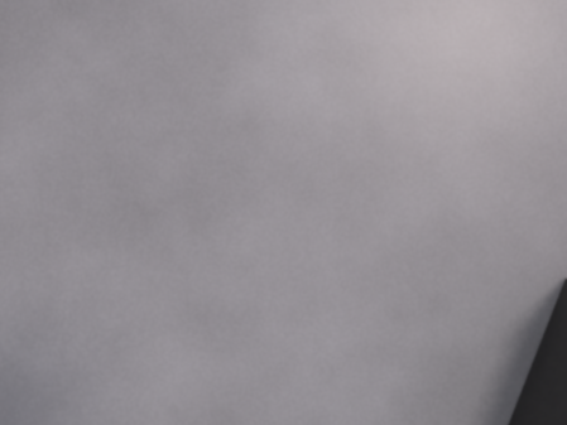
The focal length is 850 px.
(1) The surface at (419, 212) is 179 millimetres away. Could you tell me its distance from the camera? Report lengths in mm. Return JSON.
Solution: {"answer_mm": 179}
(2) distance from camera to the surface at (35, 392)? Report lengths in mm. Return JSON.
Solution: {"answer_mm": 179}
